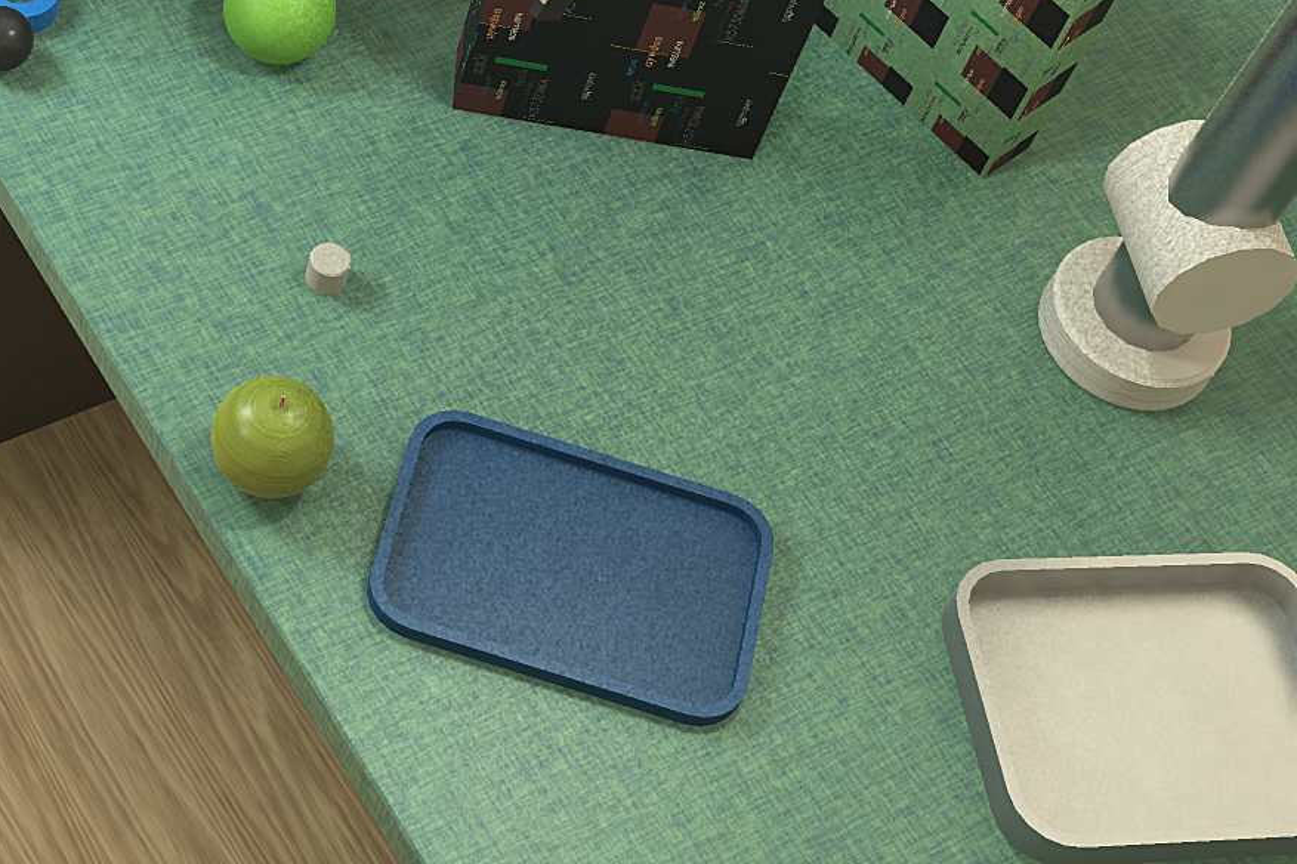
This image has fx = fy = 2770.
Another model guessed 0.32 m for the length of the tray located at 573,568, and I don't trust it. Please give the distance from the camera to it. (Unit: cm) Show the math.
True size ~ 23.3 cm
Endpoints: (389, 510), (759, 624)
Size in the image = sqrt((759 - 389)**2 + (624 - 510)**2) = 387 px
Distance from the camera = focal length * true size / size in the image = 2770 * 23.3 / 387 = 166.8 cm
